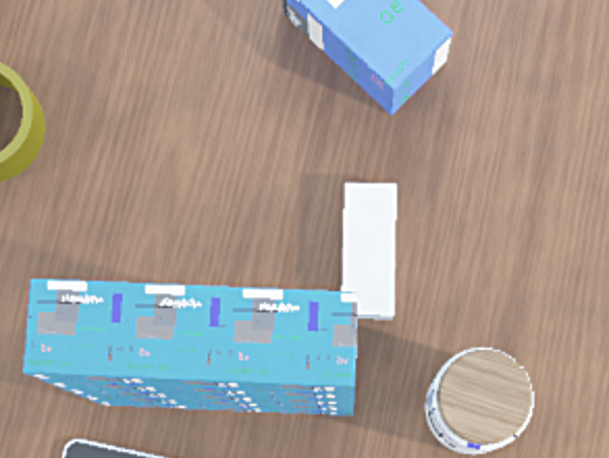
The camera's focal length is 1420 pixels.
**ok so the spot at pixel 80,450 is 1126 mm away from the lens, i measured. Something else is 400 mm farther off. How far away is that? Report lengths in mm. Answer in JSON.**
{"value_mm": 1526}

